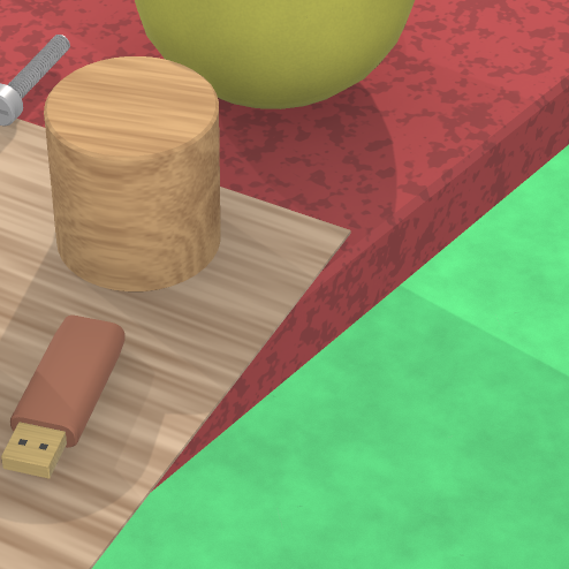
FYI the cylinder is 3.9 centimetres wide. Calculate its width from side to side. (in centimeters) 3.9 cm
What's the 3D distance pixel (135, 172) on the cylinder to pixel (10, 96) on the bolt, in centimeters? about 8.1 cm
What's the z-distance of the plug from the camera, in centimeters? about 39.2 cm
